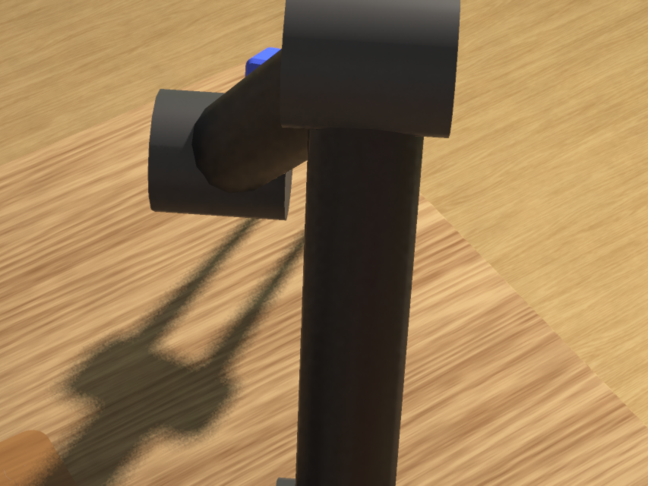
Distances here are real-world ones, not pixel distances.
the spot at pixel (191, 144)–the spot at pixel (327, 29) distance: 22.8 centimetres
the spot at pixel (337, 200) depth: 84 centimetres
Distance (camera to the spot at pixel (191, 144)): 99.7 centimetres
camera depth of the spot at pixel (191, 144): 99.7 centimetres
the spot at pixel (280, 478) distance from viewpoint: 101.1 centimetres
